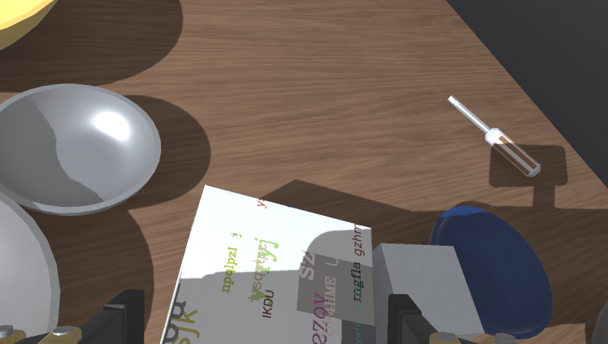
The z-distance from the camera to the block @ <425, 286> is 20 cm.
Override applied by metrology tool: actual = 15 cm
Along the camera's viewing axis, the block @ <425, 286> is 15 cm out.
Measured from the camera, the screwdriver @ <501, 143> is 27 cm away.
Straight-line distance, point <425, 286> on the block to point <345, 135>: 10 cm.
